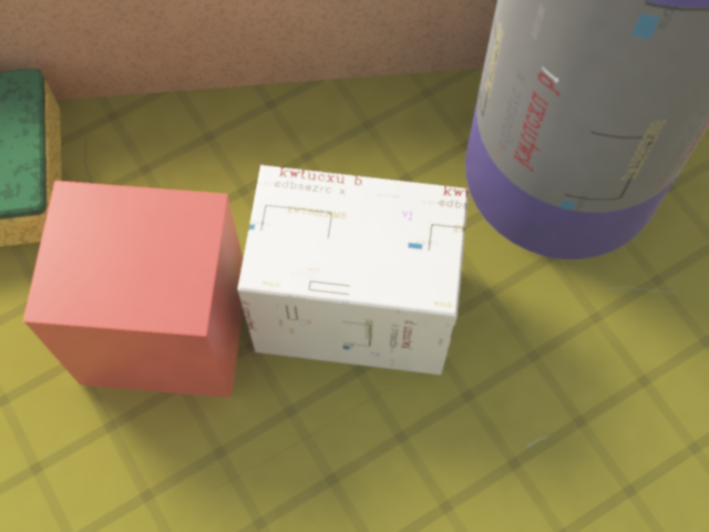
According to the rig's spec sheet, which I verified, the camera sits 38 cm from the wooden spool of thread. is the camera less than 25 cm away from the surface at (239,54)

No

